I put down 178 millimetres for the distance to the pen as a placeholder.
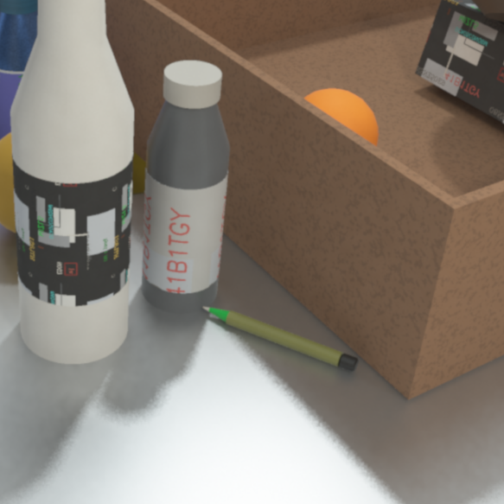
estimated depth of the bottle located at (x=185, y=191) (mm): 518
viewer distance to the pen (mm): 537
